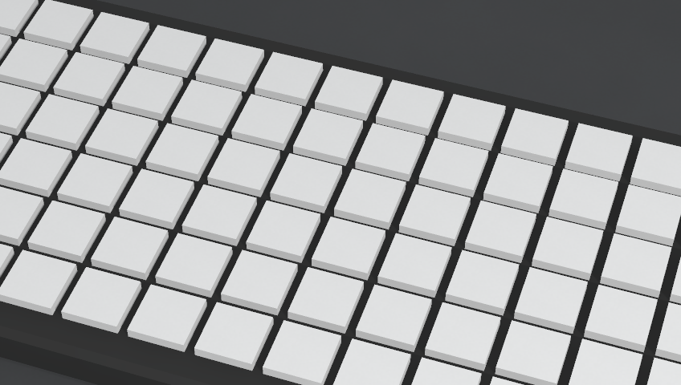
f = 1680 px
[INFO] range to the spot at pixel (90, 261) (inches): 18
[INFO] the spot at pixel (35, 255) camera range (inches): 18
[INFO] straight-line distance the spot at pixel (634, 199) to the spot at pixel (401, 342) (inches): 3
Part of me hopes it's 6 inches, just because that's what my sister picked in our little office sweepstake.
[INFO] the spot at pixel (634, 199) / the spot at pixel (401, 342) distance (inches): 3
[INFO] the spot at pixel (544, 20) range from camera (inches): 21
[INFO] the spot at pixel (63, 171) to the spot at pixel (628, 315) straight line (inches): 6
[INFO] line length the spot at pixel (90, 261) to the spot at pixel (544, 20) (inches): 7
